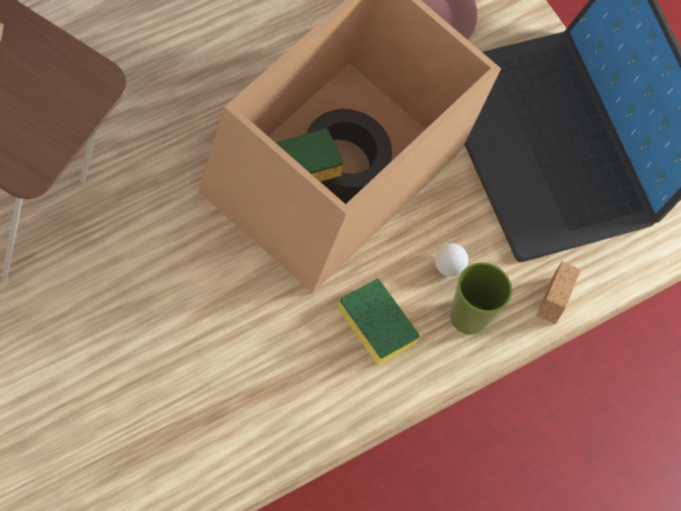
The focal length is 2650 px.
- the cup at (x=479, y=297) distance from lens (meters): 3.39
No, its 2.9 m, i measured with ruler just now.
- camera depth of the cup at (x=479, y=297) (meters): 2.9
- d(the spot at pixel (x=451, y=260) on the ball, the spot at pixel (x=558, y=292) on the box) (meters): 0.12
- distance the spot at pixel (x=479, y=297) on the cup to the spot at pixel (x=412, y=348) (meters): 0.1
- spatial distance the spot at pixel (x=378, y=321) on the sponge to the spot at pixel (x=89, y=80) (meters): 0.42
